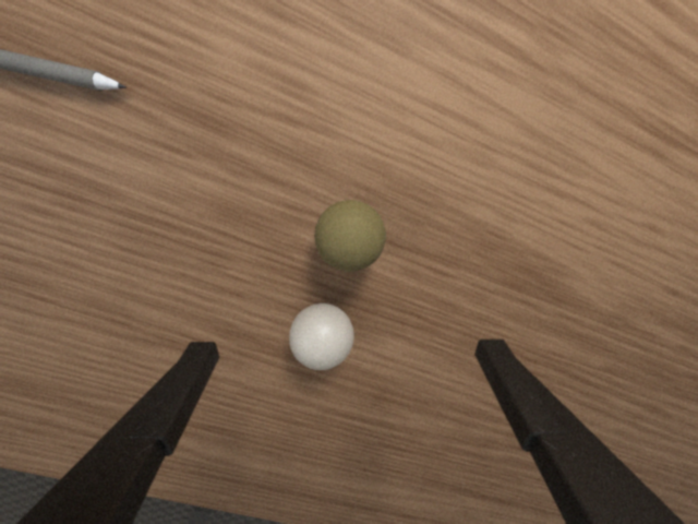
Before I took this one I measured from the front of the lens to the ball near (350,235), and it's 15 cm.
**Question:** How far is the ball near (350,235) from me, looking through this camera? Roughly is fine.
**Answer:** 15 cm

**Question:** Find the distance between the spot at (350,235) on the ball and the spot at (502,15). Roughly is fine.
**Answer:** 13 cm

